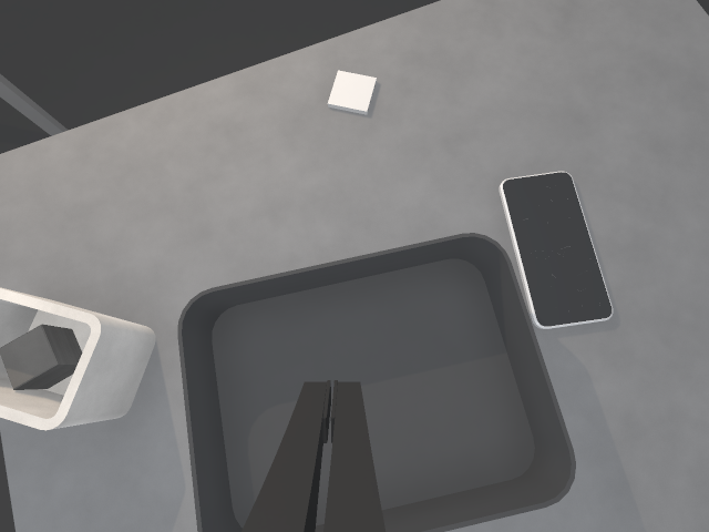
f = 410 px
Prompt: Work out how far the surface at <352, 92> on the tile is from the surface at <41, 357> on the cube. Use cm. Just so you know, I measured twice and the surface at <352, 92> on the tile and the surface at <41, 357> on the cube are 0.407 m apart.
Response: 40.7

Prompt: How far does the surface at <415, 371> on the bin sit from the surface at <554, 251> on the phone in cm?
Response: 18.5

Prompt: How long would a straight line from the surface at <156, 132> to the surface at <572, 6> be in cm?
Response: 52.1

